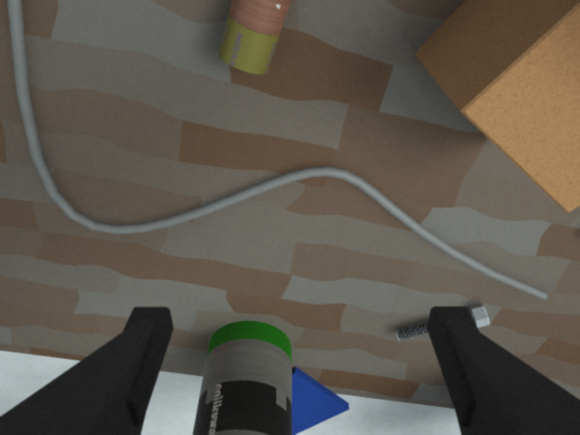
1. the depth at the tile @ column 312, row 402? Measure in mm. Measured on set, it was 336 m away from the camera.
It looks closer to 336 mm, so I'd double-check that 336 m.
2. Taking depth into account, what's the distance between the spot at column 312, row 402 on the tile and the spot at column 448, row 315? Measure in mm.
261 mm
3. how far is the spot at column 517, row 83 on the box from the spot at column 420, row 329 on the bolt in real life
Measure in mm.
189 mm
